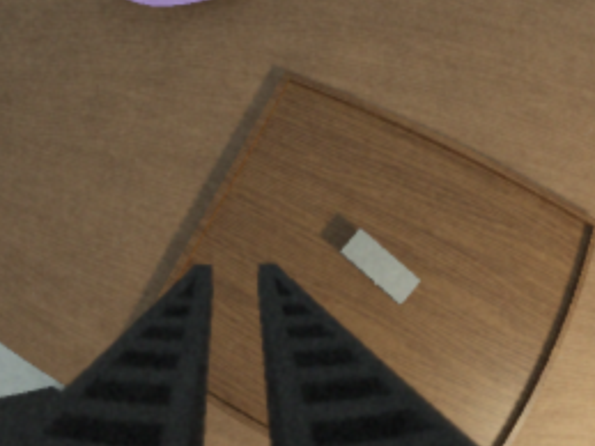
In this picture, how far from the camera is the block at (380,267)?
About 280 mm.
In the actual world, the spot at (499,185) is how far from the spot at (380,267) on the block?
About 125 mm.
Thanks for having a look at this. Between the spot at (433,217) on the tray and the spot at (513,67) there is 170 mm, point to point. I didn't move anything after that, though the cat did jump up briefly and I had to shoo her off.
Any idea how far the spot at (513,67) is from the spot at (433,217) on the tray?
170 mm.
